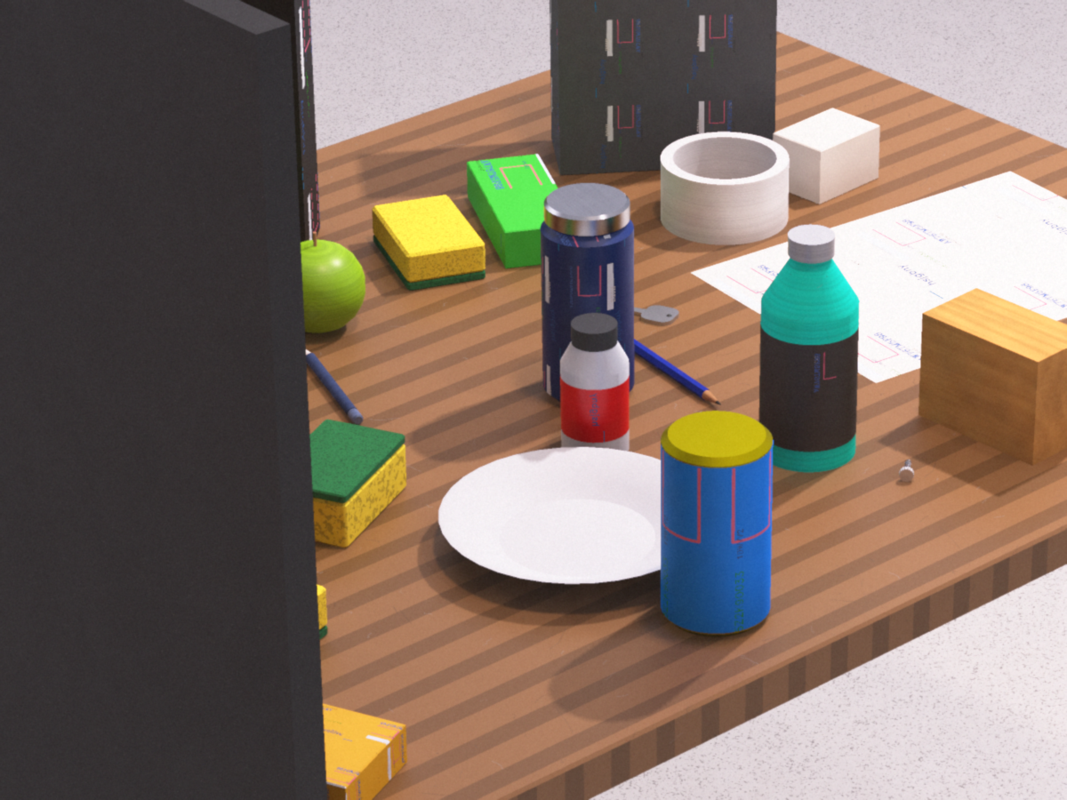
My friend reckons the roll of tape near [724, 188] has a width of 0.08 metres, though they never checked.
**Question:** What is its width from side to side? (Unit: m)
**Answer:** Edge to edge, the roll of tape near [724, 188] spans 0.09 metres.

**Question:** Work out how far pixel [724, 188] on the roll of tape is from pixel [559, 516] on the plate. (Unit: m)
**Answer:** Going straight from pixel [724, 188] on the roll of tape to pixel [559, 516] on the plate covers 0.42 metres.

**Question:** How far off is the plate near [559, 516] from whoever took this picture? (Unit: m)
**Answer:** Measured from the camera, the plate near [559, 516] is 2.4 metres away.

